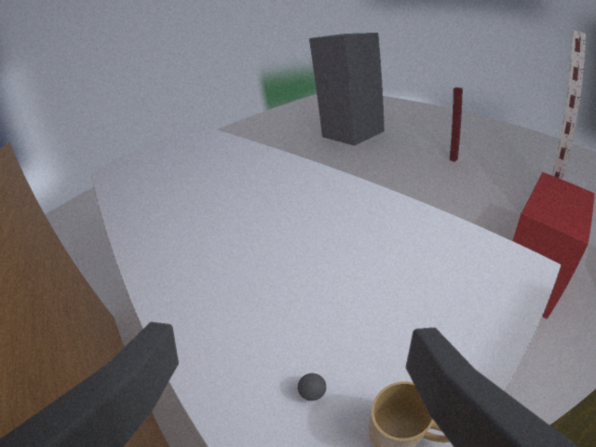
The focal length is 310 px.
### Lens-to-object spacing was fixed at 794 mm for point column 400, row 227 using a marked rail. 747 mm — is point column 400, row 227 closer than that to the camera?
No

